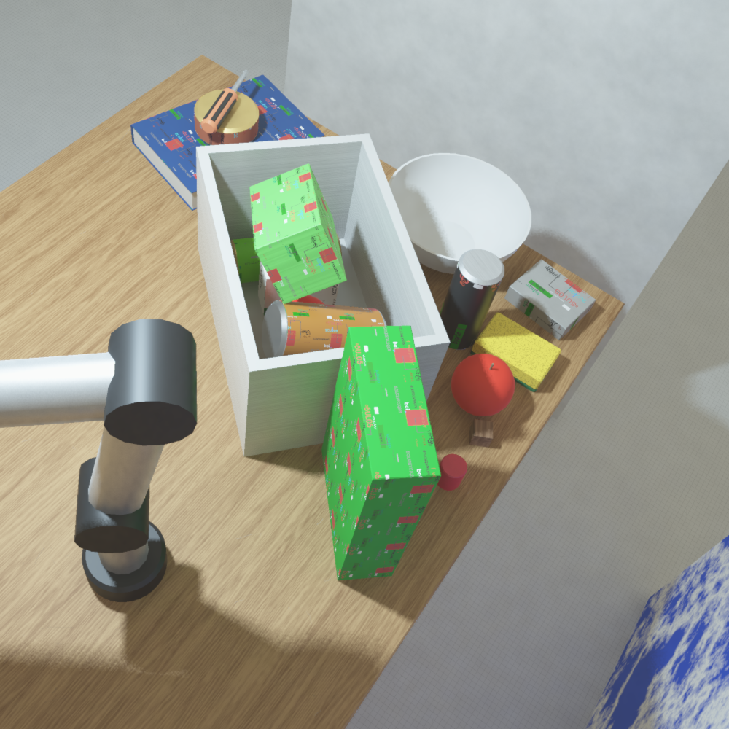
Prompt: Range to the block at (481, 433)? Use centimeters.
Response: 97 centimeters

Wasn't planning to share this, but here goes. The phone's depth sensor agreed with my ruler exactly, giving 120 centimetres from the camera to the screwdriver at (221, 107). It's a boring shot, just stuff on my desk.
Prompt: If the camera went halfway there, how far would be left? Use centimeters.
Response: 60 centimeters

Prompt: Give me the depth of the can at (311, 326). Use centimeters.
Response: 95.6 centimeters

